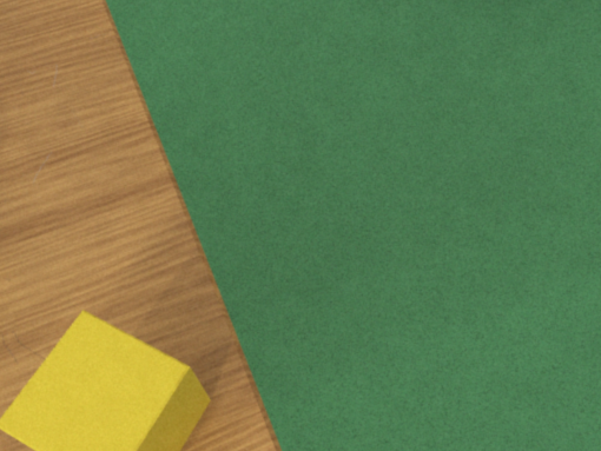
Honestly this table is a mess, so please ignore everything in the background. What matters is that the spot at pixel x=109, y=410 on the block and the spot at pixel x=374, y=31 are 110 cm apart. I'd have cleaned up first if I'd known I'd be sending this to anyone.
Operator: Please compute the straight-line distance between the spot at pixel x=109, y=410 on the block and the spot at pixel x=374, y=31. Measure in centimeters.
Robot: 110 cm
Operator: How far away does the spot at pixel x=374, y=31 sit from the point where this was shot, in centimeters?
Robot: 114.5 cm
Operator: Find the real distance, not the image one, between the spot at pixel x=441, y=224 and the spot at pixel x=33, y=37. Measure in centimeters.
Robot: 75 cm
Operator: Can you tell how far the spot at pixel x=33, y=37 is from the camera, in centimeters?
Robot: 25.5 cm
